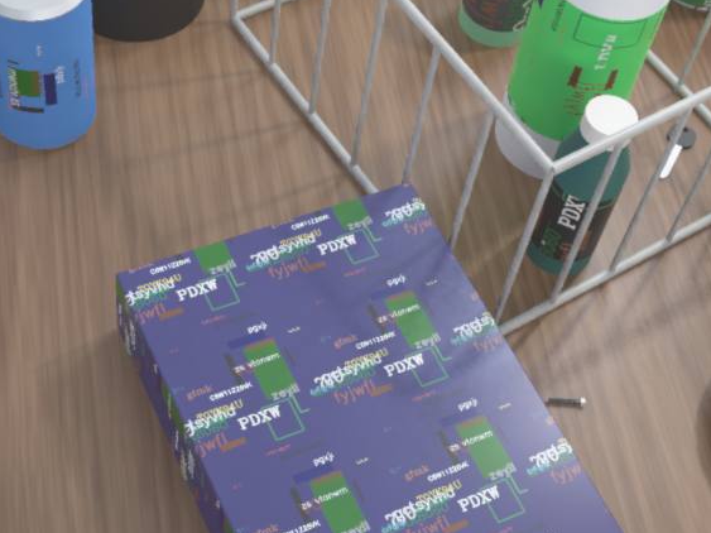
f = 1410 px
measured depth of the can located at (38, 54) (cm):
81.5
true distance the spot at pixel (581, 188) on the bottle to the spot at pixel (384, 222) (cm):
11.6
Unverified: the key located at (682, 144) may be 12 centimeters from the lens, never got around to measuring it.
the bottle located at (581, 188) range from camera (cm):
81.3
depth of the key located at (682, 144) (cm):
95.4
